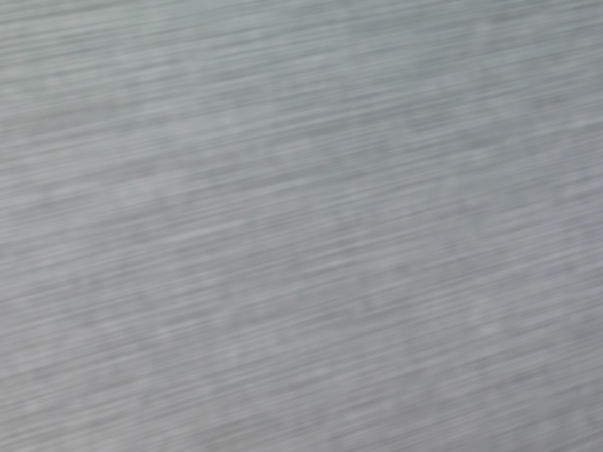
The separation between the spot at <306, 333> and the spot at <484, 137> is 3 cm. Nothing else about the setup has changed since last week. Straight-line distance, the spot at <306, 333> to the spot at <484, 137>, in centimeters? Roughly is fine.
3 cm
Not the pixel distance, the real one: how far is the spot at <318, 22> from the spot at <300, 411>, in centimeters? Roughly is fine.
approx. 5 cm
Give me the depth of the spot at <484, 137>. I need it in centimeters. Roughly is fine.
approx. 22 cm
